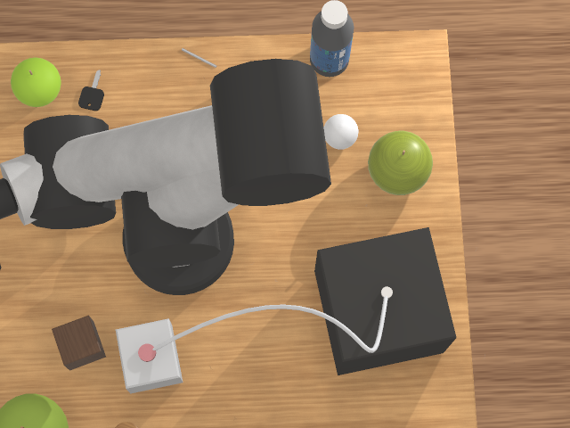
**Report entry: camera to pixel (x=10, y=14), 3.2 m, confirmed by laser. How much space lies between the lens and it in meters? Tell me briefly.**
3.2 metres from the camera.

